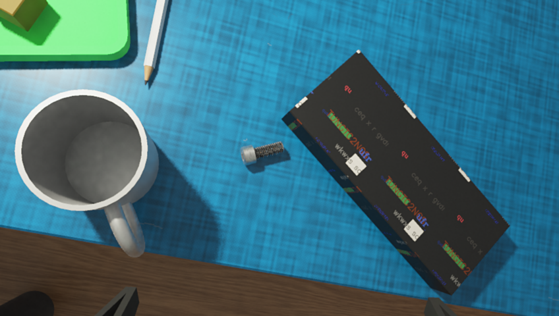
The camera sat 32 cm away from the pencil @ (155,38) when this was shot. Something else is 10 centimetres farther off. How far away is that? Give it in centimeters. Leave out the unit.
42
